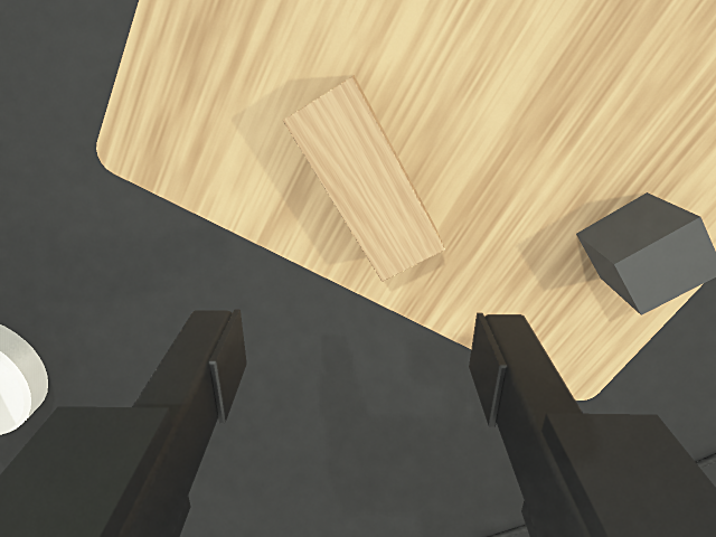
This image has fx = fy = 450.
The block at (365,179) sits 226 mm from the camera.
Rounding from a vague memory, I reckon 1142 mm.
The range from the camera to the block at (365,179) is 226 mm.
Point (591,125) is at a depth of 250 mm.
